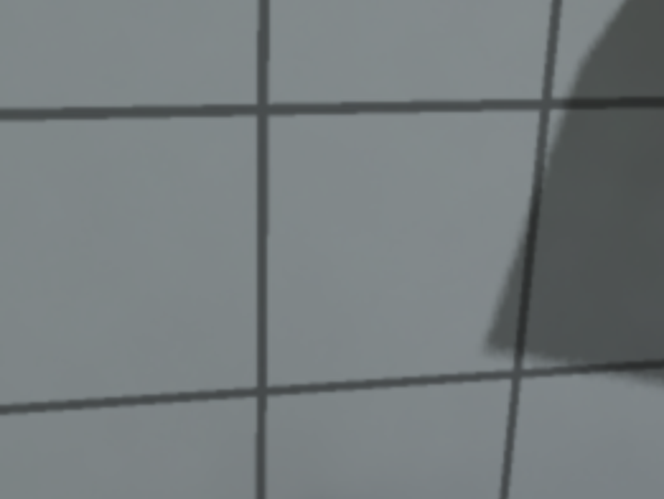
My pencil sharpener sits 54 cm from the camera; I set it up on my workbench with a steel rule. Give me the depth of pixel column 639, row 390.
It's roughly 14 cm from the lens.

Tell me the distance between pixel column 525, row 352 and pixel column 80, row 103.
Roughly 7 cm in a straight line.

